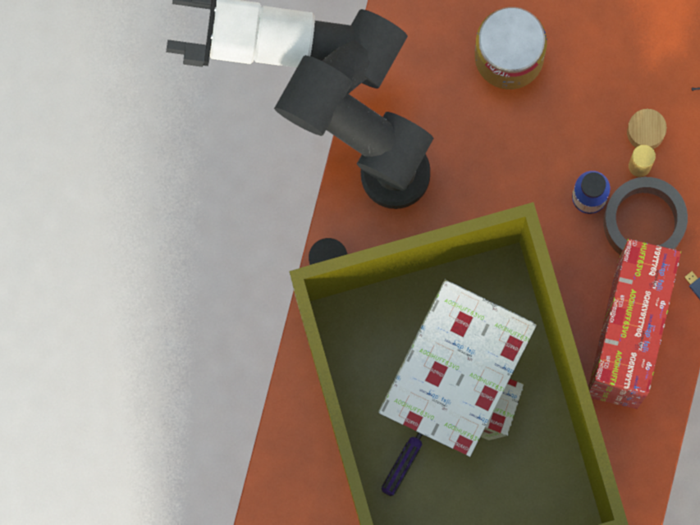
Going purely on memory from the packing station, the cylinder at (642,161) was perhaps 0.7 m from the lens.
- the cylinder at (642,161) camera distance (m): 4.2
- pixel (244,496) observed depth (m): 4.2
